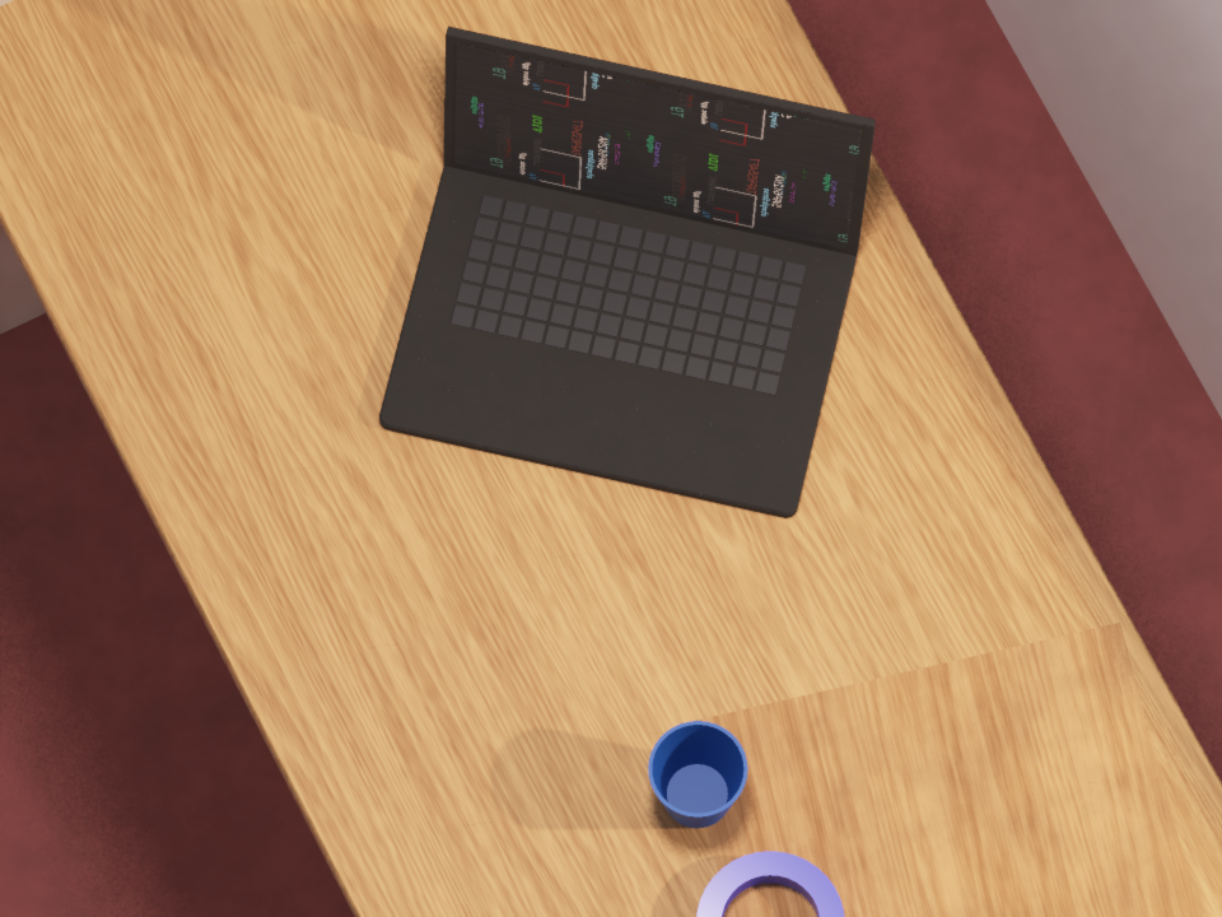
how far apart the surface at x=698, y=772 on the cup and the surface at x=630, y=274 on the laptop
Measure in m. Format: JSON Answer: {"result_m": 0.41}
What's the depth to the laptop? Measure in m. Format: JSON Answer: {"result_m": 5.2}
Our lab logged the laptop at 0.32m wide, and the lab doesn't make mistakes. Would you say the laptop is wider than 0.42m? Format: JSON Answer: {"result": false}
